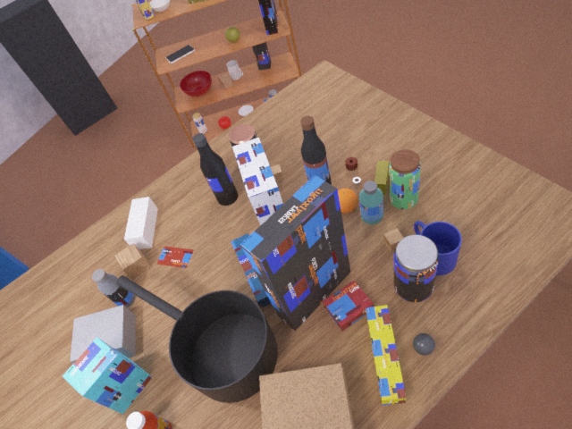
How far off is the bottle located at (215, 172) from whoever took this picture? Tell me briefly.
Estimated at 110.6 centimetres.

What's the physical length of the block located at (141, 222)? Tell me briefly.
My estimate is 13.5 centimetres.

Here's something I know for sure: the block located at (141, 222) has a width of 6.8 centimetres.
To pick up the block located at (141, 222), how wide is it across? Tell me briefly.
Using the given value, 6.8 centimetres.

